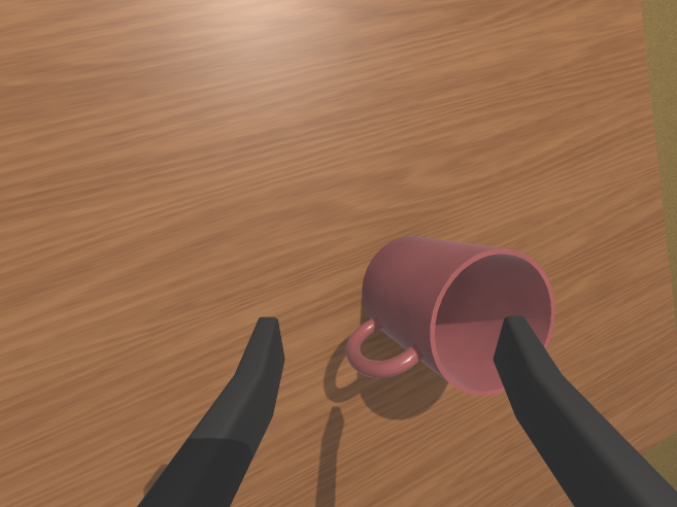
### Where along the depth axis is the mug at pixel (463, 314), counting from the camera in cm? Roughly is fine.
The depth is 30 cm.

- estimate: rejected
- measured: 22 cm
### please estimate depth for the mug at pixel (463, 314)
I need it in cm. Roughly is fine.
That's 22 cm.

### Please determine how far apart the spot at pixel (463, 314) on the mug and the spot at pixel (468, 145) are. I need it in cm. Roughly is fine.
Straight line: 10 cm.

